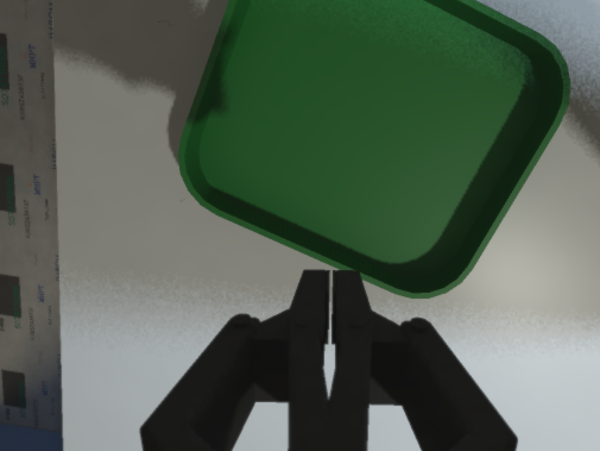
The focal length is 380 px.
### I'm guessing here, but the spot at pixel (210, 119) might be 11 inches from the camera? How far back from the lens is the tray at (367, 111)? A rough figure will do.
9 inches.

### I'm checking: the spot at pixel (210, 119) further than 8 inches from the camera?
Yep.

